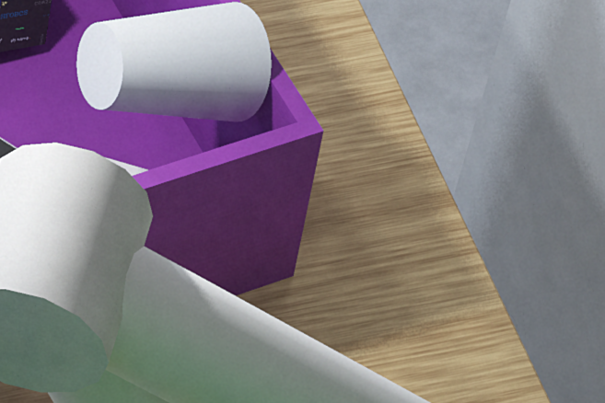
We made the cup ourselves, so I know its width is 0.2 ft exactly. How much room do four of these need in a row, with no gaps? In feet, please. 0.8
